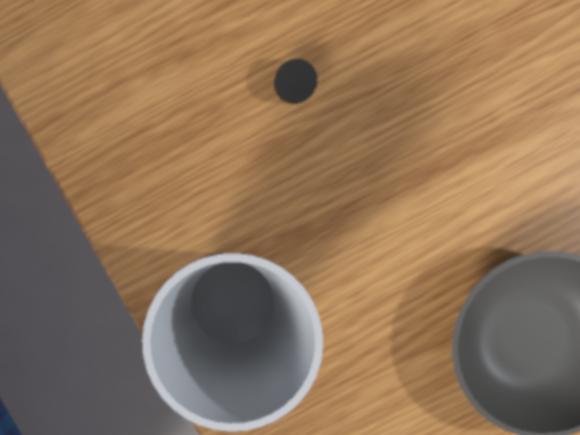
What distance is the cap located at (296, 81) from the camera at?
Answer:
Around 400 mm.
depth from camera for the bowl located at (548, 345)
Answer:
Around 425 mm.
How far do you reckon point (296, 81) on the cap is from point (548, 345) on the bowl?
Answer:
Around 193 mm.
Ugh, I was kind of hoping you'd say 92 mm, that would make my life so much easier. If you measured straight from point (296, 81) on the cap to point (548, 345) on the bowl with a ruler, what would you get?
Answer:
Around 193 mm.
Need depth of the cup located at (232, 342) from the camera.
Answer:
Around 413 mm.
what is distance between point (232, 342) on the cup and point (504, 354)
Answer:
Around 145 mm.
